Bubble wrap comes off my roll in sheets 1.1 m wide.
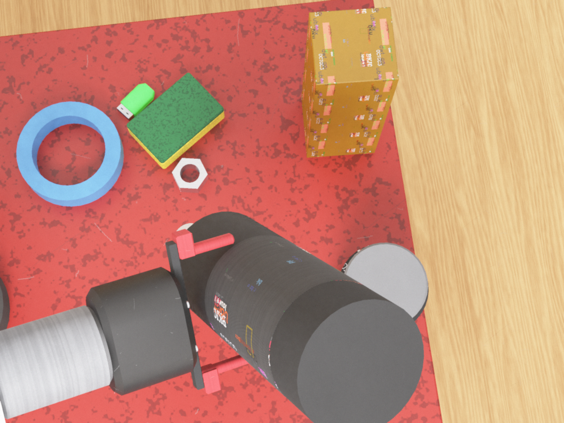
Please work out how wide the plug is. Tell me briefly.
About 0.023 m.
